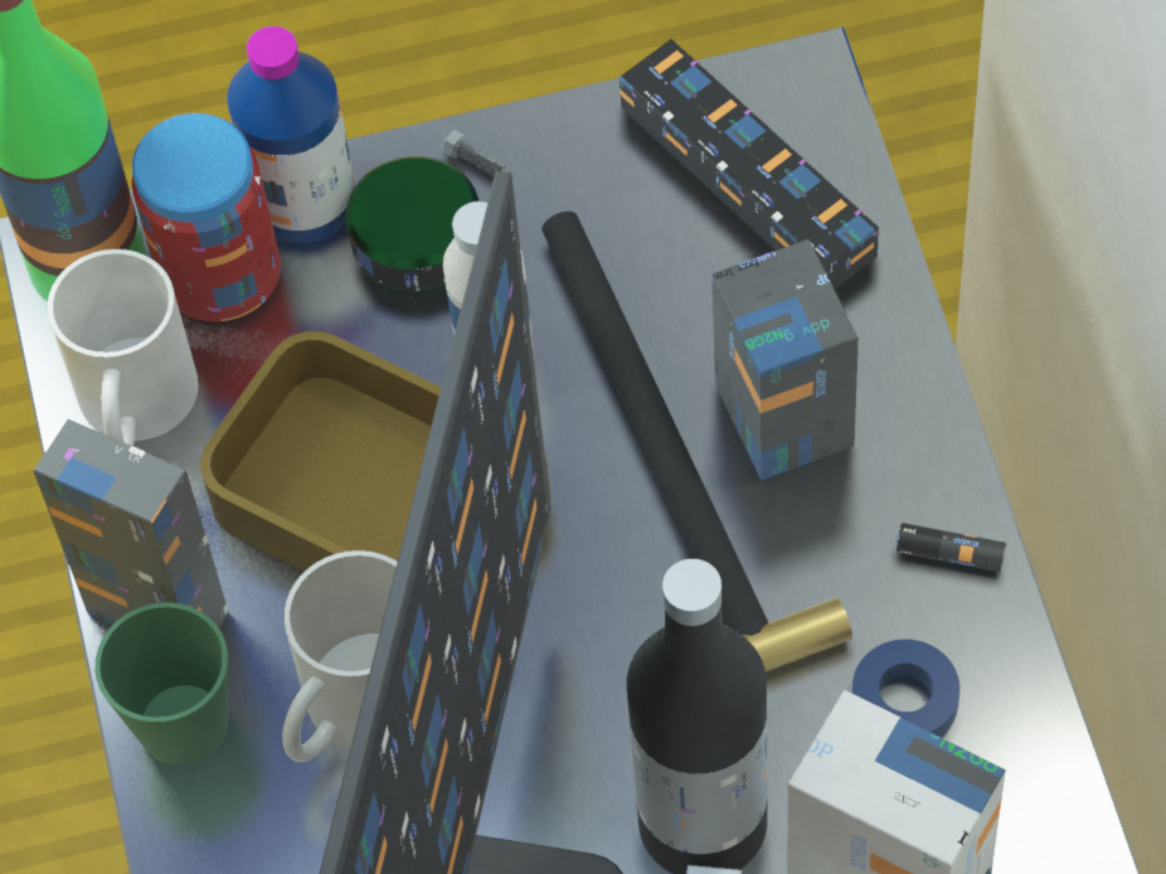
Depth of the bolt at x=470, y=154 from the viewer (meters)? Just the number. 2.3
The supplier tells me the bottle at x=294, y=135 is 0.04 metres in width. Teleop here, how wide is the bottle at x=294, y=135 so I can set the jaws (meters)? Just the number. 0.04
